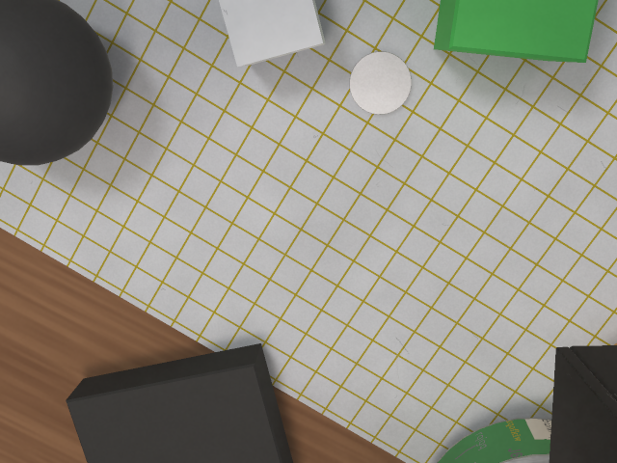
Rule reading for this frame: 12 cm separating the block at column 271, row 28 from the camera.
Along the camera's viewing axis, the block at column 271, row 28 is 12 cm out.
